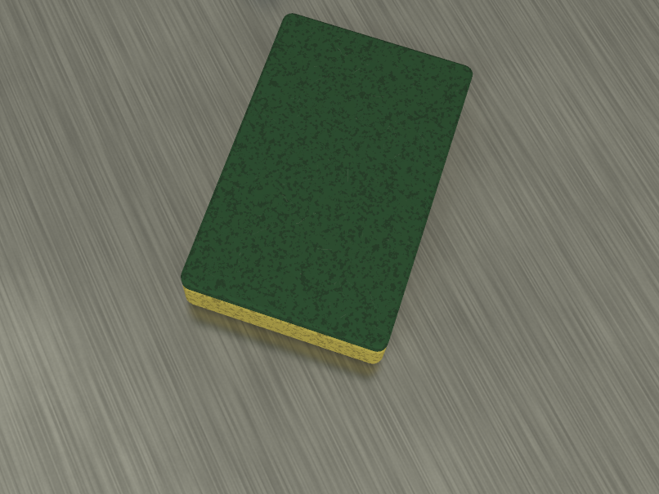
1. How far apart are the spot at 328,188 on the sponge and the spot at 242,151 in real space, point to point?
Close to 0.034 m.
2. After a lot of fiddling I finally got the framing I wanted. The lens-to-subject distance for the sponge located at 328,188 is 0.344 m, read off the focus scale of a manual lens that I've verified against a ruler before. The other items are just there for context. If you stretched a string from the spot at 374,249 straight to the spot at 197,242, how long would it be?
It comes to 0.057 m.
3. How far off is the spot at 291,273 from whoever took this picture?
0.333 m from the camera.
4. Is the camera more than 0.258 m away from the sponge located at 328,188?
yes
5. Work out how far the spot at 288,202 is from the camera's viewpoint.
Depth: 0.342 m.
